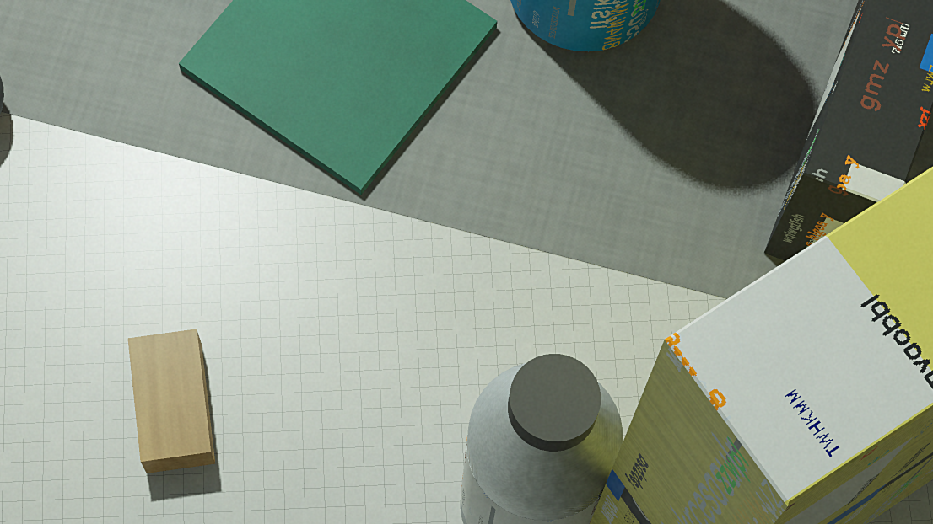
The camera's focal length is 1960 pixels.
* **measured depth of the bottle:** 66 cm.
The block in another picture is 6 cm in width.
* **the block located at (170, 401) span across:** 3 cm.
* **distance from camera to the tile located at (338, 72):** 84 cm.
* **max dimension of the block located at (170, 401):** 5 cm.
